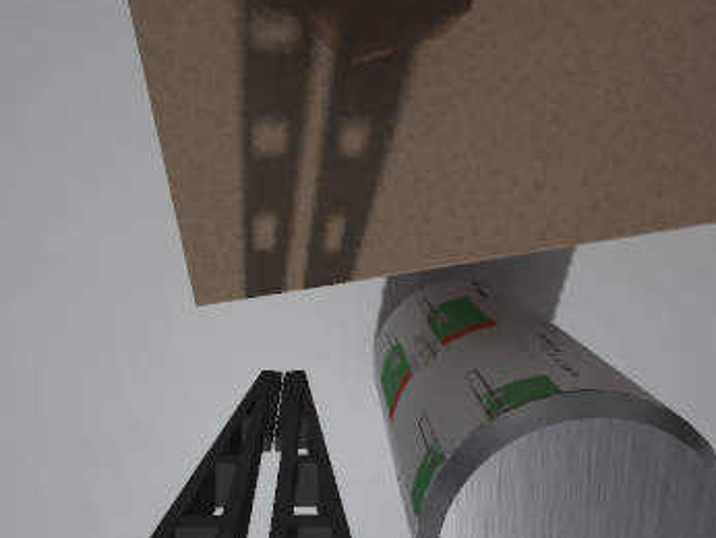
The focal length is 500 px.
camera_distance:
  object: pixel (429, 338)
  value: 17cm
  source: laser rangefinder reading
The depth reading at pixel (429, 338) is 17cm.
